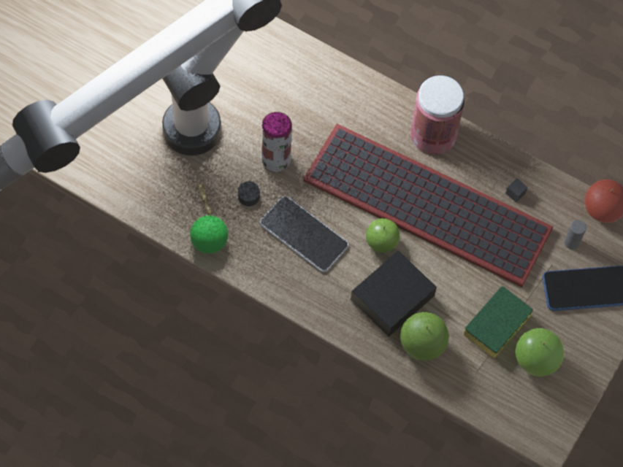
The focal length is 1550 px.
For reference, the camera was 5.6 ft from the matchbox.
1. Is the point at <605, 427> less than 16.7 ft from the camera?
yes
